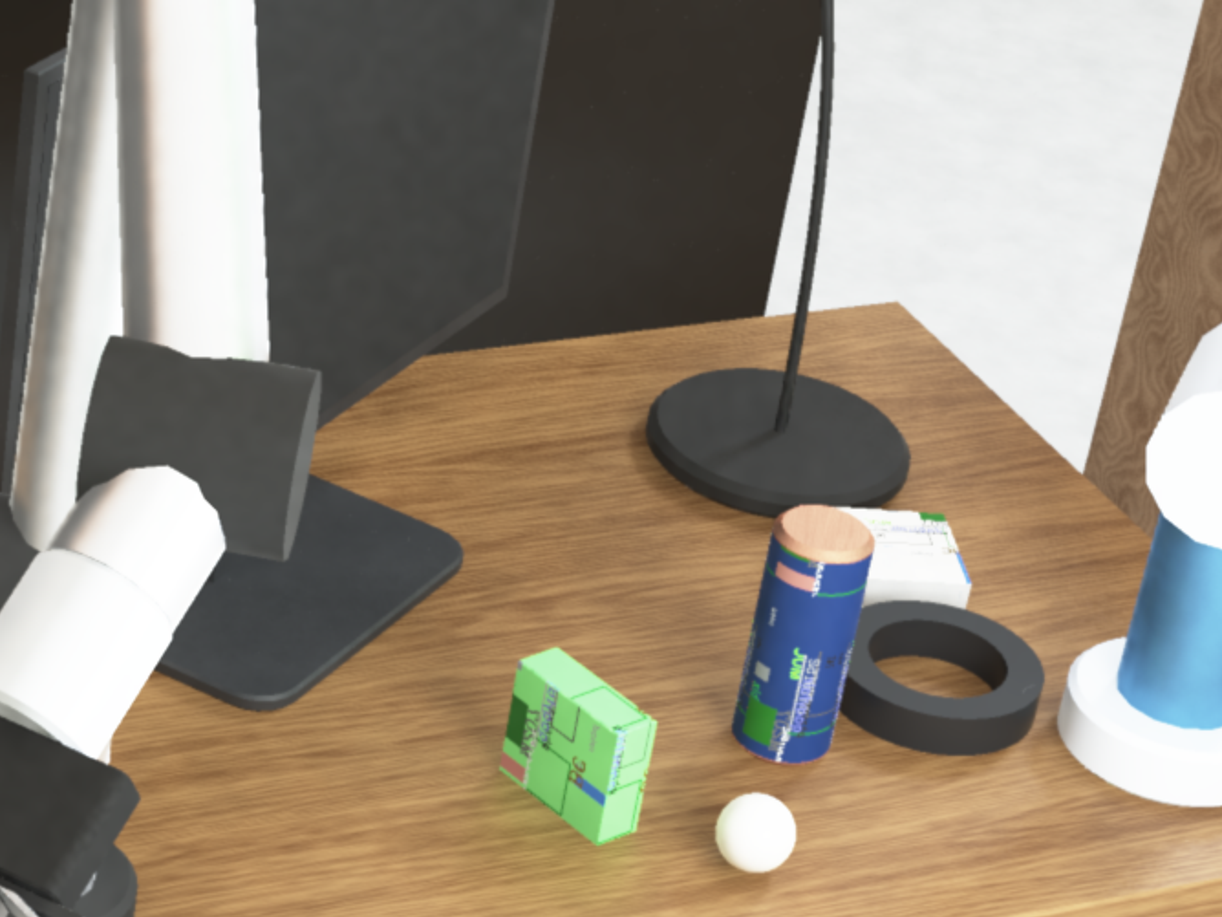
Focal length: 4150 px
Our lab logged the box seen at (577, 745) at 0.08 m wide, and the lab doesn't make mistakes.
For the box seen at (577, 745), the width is 0.08 m.
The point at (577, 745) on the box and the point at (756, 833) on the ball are 0.1 m apart.
